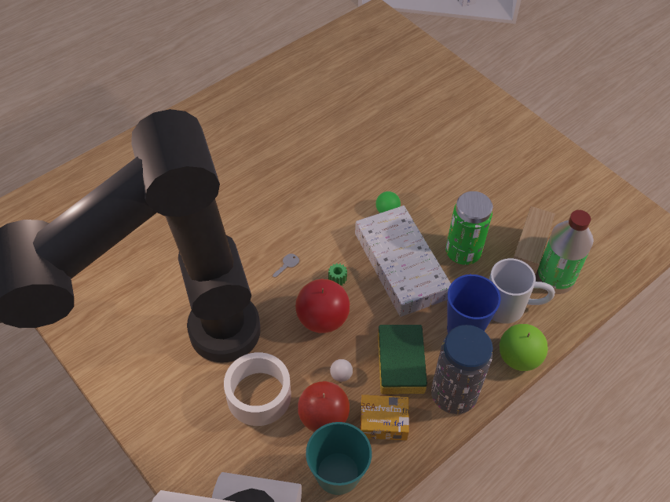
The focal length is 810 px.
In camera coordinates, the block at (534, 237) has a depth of 51.4 inches.
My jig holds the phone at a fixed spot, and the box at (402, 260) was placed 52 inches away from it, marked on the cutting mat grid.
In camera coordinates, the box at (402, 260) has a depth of 52 inches.
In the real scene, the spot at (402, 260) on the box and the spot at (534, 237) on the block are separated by 8.5 inches, point to point.
